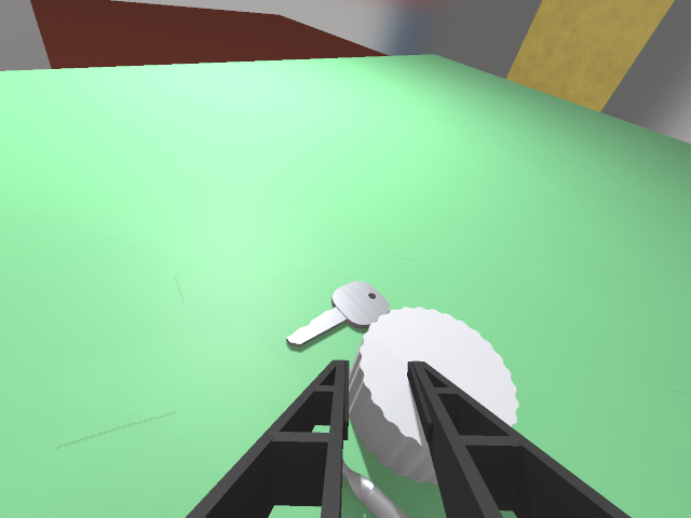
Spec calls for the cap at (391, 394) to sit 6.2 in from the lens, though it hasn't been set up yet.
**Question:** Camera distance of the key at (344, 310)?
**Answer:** 6.5 in or so.

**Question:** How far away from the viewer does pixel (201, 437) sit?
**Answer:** I'd estimate 4.5 in.

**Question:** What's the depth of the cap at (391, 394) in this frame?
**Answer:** Maybe 4.4 in.

